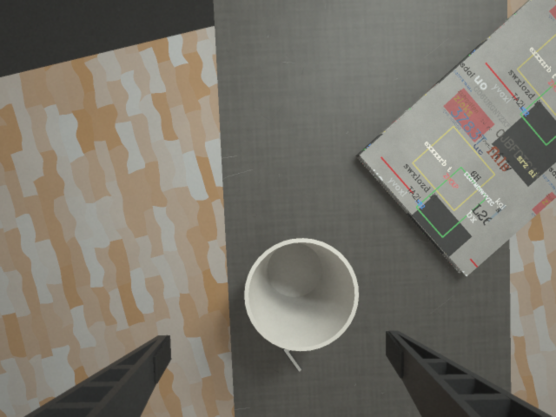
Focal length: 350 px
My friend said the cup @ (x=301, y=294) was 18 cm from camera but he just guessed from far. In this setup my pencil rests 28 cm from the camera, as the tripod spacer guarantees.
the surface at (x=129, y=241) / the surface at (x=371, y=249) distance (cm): 23.7
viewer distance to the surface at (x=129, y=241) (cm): 34.4
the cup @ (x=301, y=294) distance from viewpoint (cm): 34.5
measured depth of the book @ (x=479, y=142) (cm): 33.1
